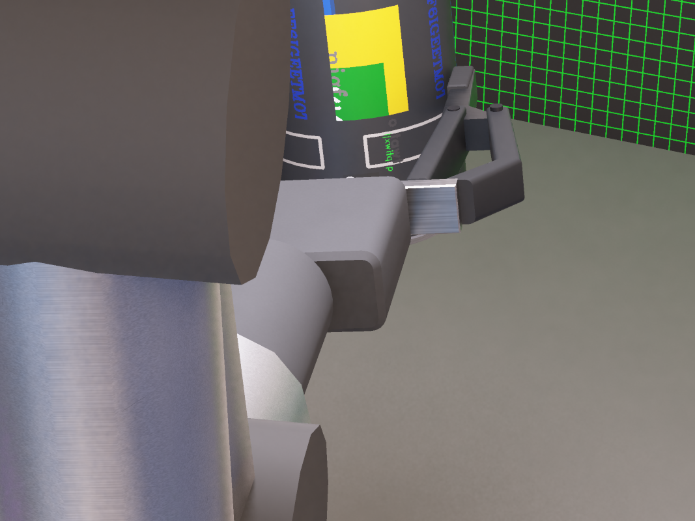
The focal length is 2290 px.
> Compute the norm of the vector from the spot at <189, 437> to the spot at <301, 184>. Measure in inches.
~11 in.
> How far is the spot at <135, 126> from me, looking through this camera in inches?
~15.7 in.
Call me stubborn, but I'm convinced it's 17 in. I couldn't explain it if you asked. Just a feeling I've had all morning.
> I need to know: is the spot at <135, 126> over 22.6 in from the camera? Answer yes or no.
No.
